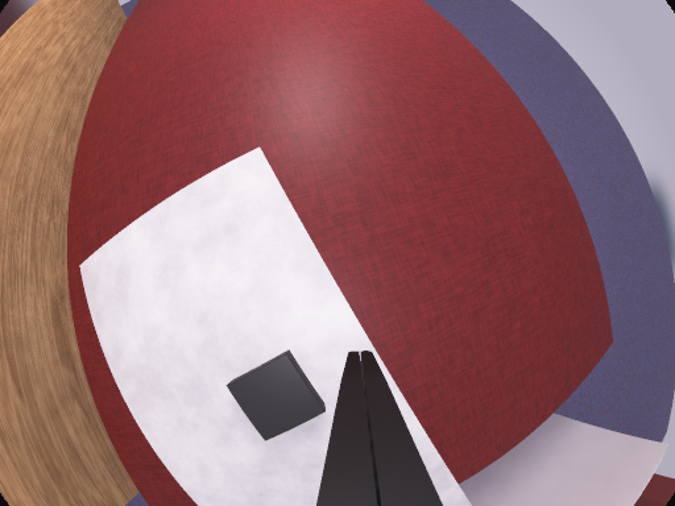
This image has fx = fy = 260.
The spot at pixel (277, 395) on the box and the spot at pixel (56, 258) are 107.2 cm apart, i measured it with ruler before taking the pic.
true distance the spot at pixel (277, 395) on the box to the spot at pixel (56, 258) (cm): 107.2
